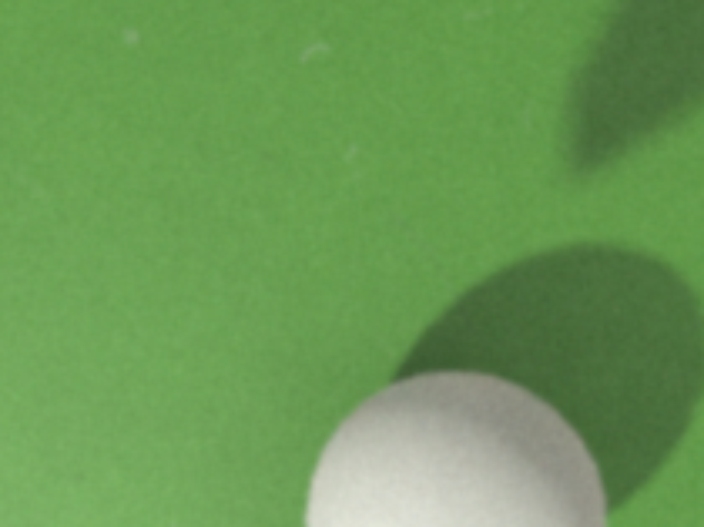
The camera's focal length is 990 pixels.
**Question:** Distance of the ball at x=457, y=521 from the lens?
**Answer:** 178 millimeters

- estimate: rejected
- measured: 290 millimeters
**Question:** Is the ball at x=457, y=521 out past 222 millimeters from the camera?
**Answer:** yes

